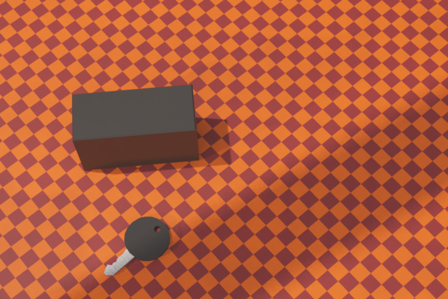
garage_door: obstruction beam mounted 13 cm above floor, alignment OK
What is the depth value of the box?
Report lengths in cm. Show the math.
True span ≈ 7.1 cm
Edge pixels: (72, 132), (196, 122)
Apparent span = √((196 - 72)² + (132 - 122)²) = 124 px
Focal length ≈ 840 px
Depth = focal length · true span / apparent span = 840 · 7.1 / 124 = 48.1 cm
